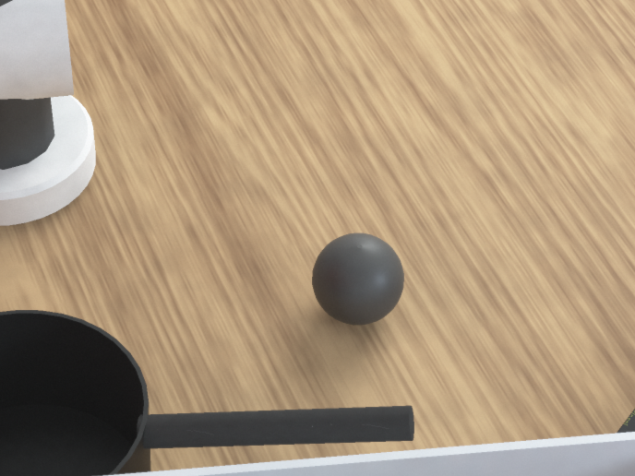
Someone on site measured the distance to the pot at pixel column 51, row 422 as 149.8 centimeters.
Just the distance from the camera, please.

149.8 centimeters.

